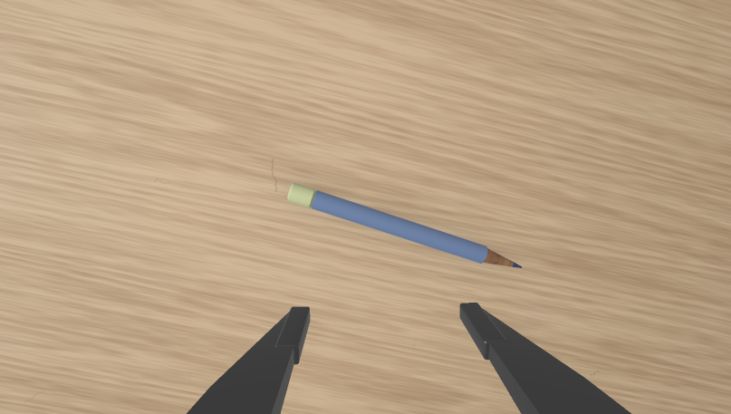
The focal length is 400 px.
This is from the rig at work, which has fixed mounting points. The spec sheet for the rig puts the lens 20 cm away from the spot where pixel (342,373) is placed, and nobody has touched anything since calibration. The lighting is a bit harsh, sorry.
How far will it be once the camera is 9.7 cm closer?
10.3 cm
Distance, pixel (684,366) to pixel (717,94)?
14 cm
